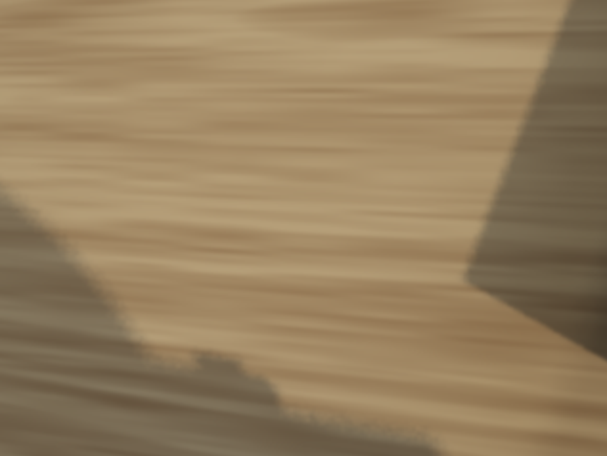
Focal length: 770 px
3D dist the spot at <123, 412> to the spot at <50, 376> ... 1.3 centimeters.
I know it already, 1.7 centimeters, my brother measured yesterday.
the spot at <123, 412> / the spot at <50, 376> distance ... 1.7 centimeters.
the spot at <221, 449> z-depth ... 13.7 centimeters.
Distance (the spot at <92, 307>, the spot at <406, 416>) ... 6.3 centimeters.
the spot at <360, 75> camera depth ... 14.4 centimeters.
